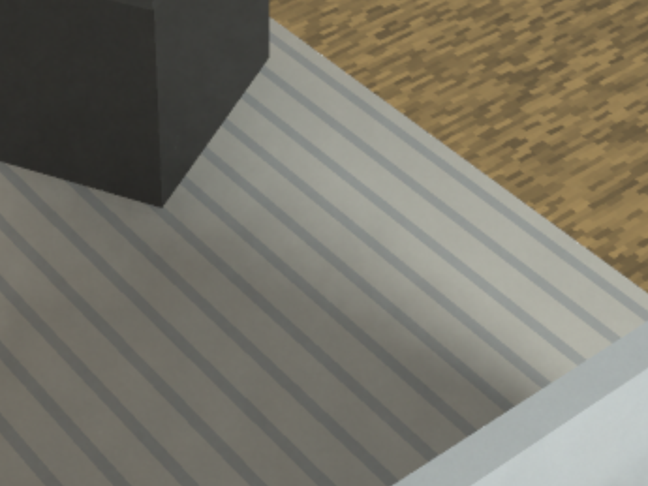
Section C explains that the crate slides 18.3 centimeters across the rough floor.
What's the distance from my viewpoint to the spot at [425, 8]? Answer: About 245.9 centimeters
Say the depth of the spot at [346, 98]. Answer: About 77.1 centimeters
